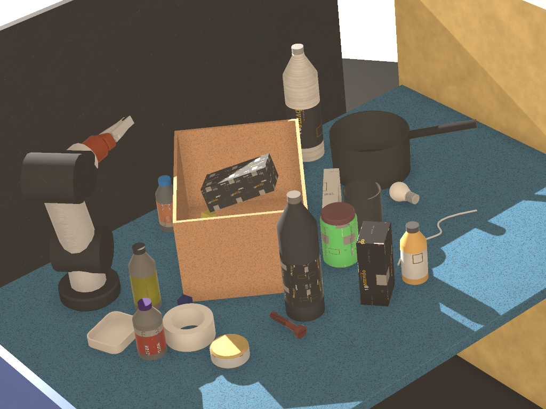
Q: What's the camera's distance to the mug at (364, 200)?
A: 3.9 m
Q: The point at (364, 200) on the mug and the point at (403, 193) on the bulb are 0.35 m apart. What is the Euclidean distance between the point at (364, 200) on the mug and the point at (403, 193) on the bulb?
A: 0.35 m
